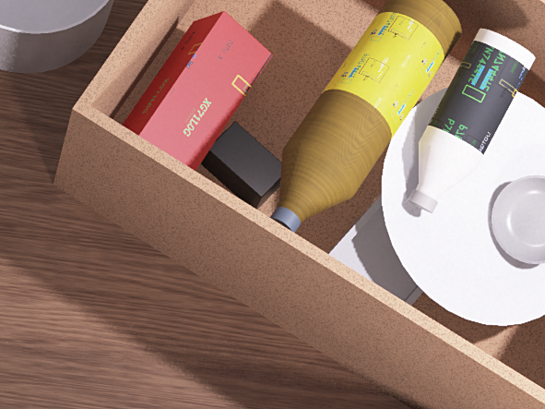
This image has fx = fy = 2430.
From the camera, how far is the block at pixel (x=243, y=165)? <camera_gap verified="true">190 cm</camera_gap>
That's 190 cm.

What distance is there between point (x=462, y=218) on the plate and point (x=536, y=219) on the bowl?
I get 6 cm.

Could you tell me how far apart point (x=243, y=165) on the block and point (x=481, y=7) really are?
23 cm

